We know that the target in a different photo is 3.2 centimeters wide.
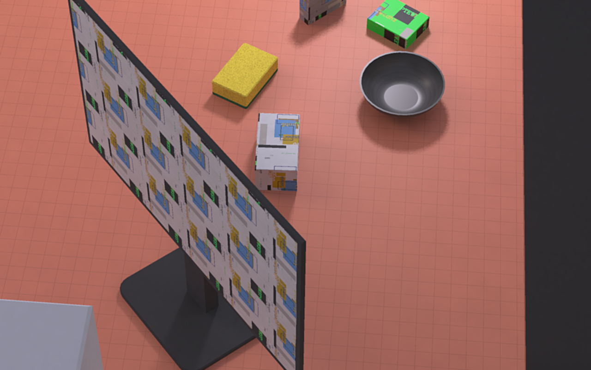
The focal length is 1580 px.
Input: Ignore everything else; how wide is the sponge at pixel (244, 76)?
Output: Approximately 8 centimeters
